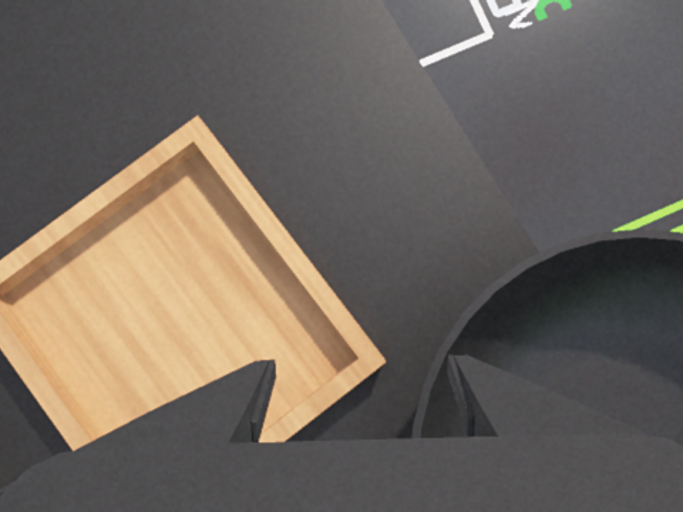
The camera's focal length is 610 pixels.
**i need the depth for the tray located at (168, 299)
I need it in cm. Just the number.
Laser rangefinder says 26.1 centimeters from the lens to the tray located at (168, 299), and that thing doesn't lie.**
26.1

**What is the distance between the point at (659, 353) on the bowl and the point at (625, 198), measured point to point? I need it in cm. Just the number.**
6.7

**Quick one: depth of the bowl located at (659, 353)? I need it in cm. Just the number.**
25

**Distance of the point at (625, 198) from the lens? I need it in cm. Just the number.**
26.1

